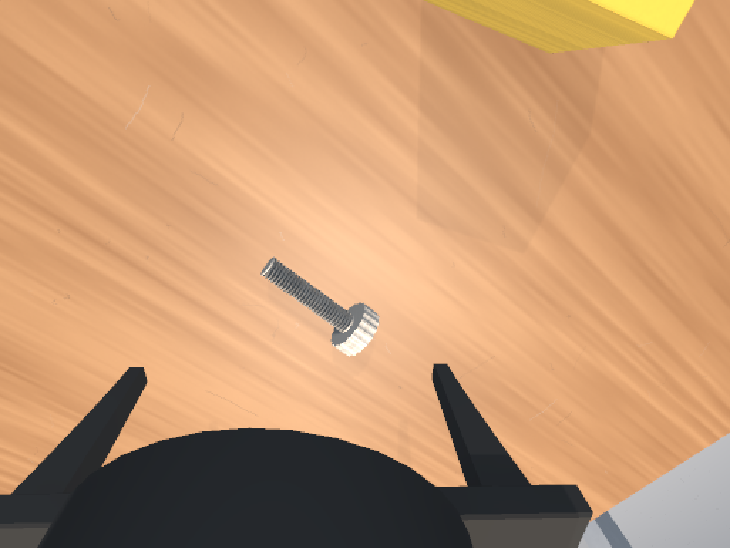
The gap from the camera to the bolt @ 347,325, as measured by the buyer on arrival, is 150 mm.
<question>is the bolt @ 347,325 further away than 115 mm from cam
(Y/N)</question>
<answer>Y</answer>
